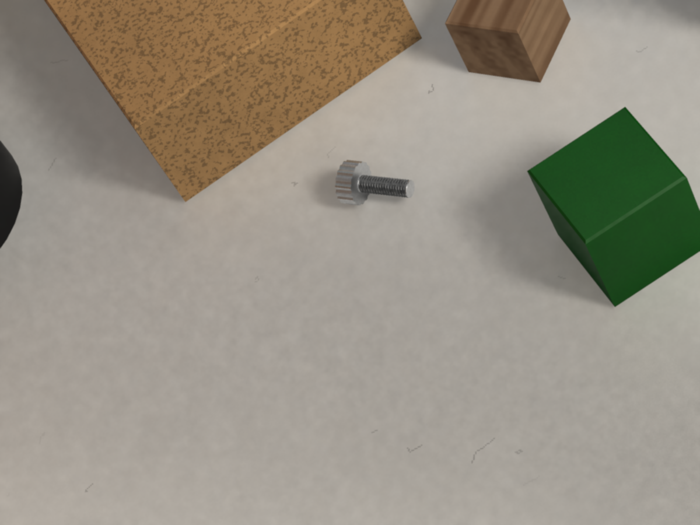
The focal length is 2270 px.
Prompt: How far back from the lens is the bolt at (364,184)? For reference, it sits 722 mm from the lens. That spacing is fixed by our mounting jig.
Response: 722 mm

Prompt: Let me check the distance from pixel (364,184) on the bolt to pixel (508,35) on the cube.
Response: 65 mm

